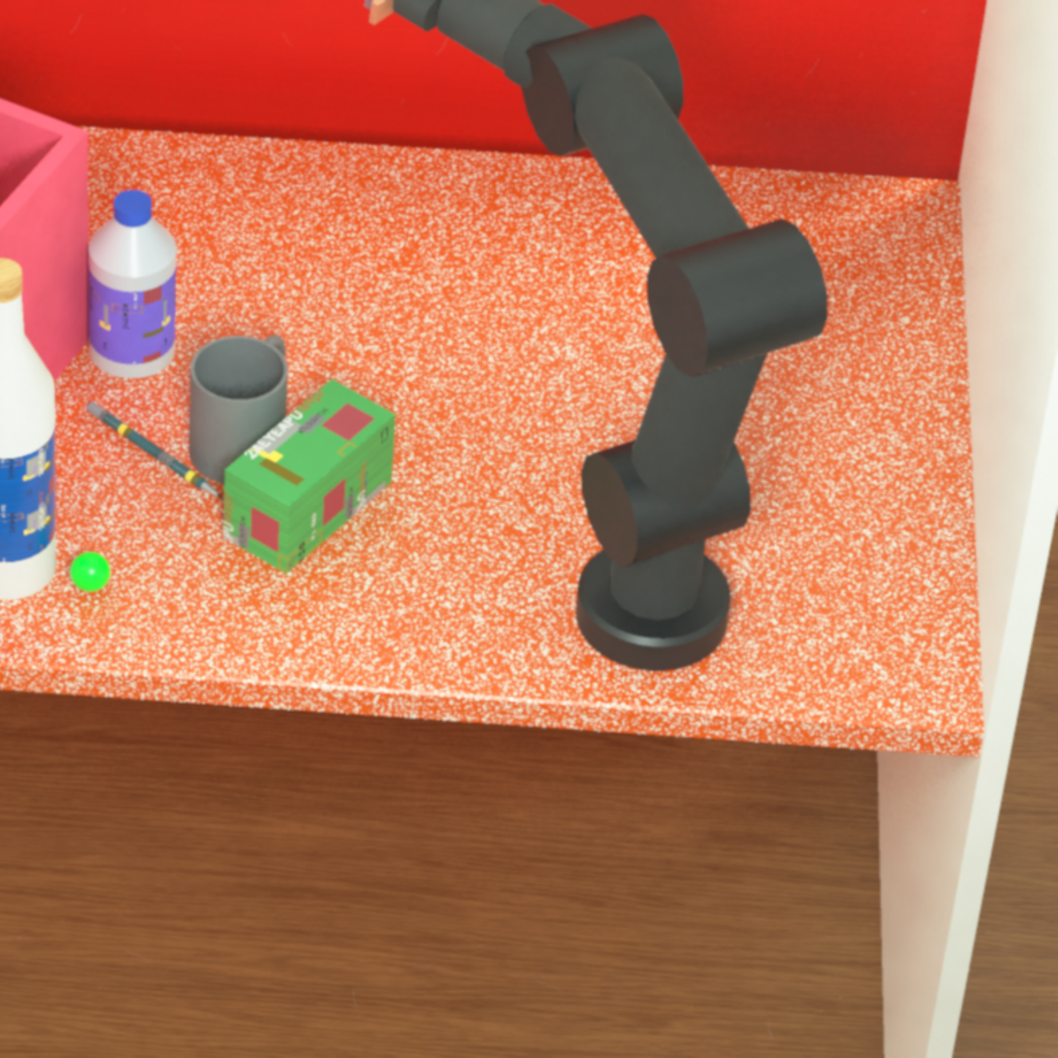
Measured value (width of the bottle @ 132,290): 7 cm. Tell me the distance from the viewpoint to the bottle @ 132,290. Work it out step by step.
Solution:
Real span = 7.0 cm, as given
Endpoints: (89, 283), (175, 283)
Span in pixels = 175 − 89 = 86 px
Focal length ≈ 4930 px
Distance = focal length × real span ÷ span in pixels = 4930 × 7.0 ÷ 86 = 401.3 cm
